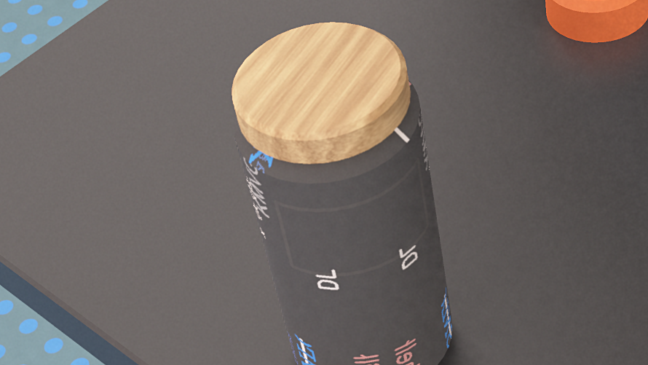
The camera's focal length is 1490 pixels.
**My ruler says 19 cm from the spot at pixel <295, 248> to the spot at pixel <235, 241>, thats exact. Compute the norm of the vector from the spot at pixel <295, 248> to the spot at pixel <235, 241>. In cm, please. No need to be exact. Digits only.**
19

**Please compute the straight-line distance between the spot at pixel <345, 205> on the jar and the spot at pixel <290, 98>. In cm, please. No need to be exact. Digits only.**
6

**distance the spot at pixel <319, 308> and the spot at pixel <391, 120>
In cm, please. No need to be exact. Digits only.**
12

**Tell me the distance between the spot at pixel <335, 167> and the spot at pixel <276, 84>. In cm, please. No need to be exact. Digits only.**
5

